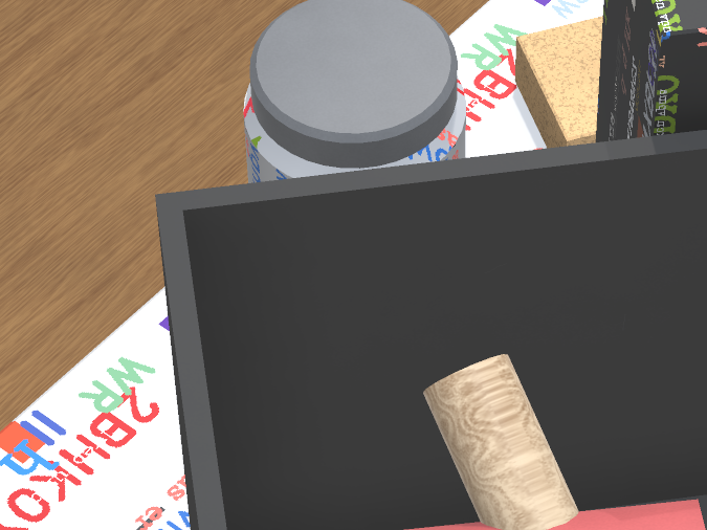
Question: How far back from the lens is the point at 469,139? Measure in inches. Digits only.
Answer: 43.1

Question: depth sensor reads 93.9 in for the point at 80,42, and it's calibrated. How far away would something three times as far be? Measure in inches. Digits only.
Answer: 281.7

